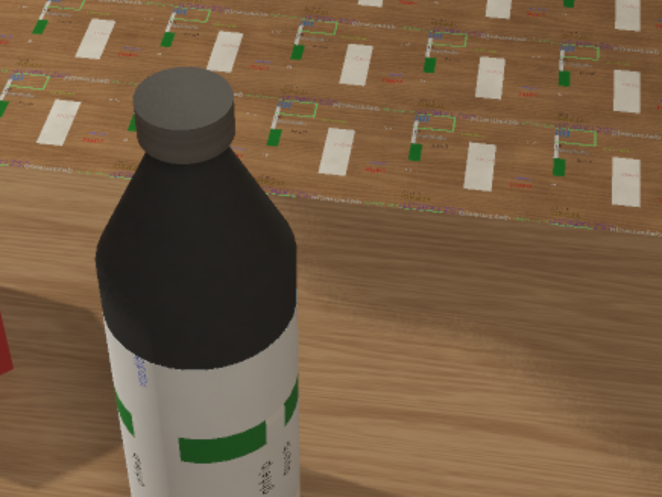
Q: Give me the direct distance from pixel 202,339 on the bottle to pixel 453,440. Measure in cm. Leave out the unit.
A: 18.4
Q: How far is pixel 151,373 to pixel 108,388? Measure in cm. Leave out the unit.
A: 15.9
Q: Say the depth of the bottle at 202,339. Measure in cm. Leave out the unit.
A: 45.2
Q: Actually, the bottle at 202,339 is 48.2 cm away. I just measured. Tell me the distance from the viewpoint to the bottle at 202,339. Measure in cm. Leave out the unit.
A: 48.2
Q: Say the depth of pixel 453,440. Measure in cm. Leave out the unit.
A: 64.3
